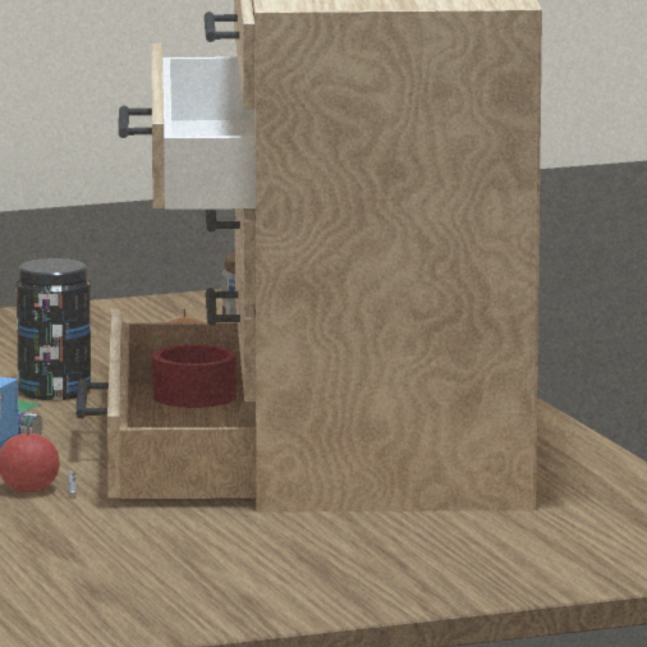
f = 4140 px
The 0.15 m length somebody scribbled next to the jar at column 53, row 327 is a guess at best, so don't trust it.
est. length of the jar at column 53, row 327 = 0.16 m
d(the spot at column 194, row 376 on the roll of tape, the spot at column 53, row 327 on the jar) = 0.18 m
